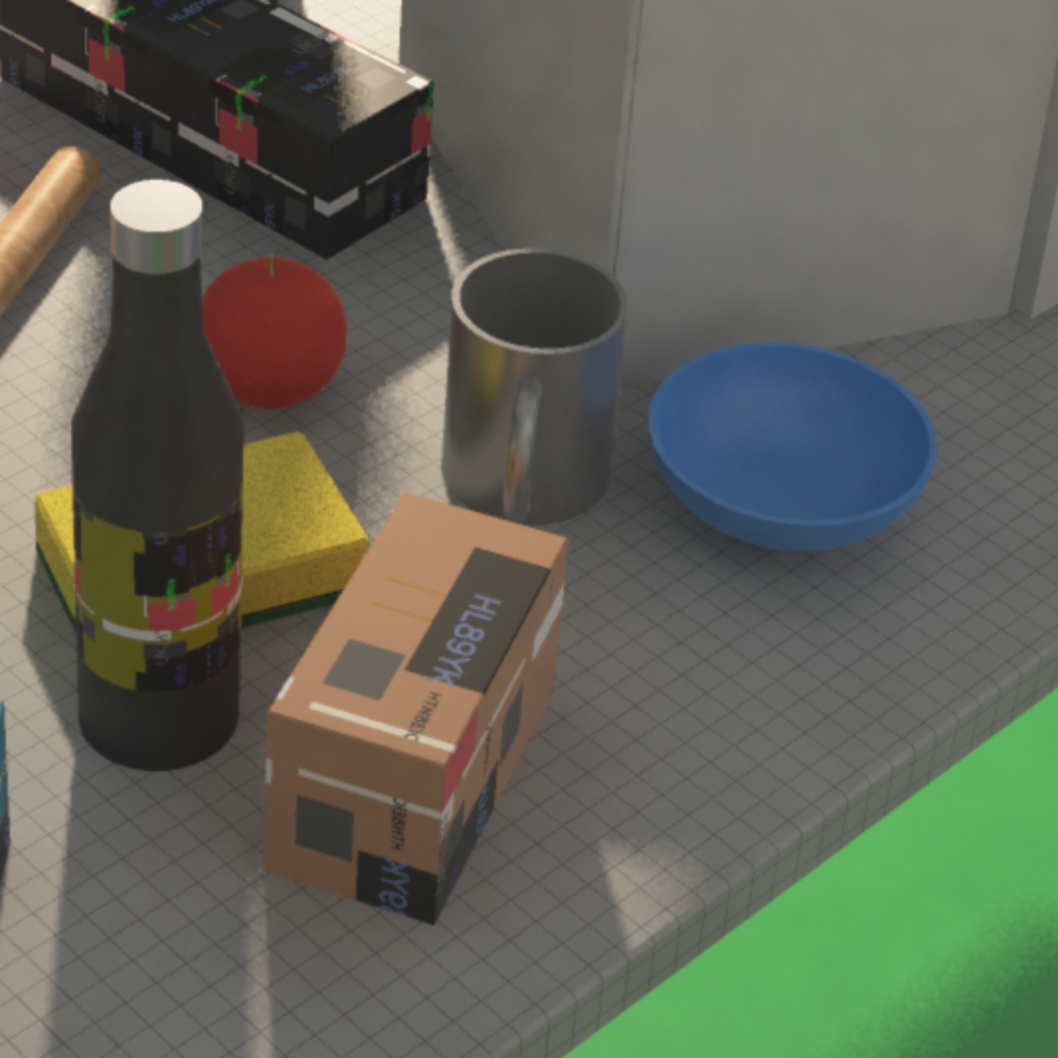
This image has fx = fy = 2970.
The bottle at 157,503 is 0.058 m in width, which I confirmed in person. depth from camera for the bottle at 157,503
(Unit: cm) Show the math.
Real span ≈ 5.8 cm (from the question)
Endpoints: (72, 475), (242, 475)
Apparent span = 242 − 72 = 170 px
Distance from the camera = focal length × real span / apparent span = 2970 × 5.8 / 170 = 101.3 cm
